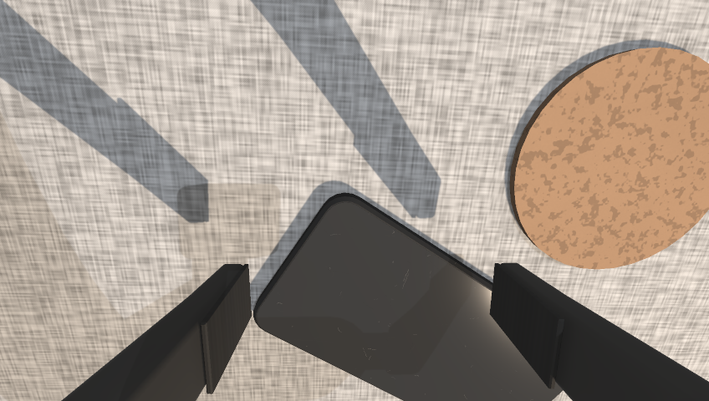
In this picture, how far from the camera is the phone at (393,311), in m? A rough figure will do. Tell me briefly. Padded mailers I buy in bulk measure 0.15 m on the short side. The camera is 0.15 m from the phone at (393,311).
